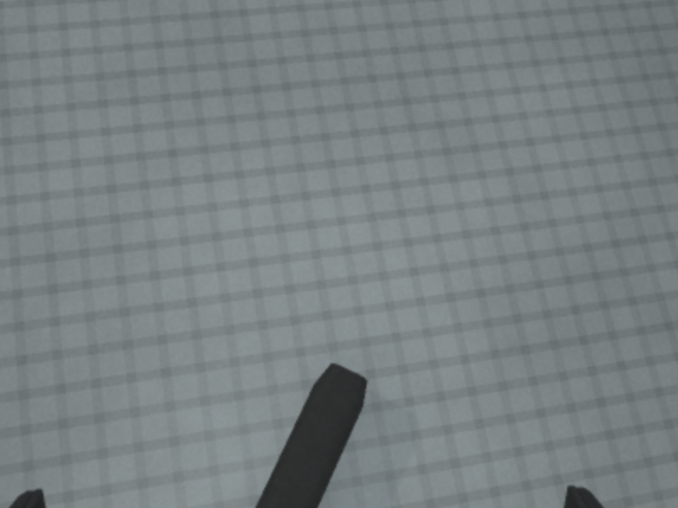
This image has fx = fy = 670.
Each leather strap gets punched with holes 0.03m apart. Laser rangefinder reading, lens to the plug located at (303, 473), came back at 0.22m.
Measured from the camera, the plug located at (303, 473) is 0.22m away.
